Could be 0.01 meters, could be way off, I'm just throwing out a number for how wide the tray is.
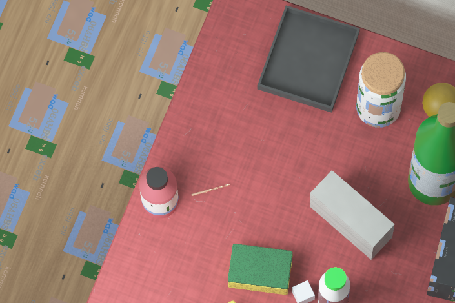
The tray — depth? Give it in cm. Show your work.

Real span ~ 11.6 cm
Endpoints: (271, 46), (345, 71)
Span in pixels = sqrt((345 - 271)**2 + (71 - 46)**2) = 78 px
Focal length ~ 2380 px
Depth = focal length * real span / span in pixels = 2380 * 11.6 / 78 = 353.9 cm
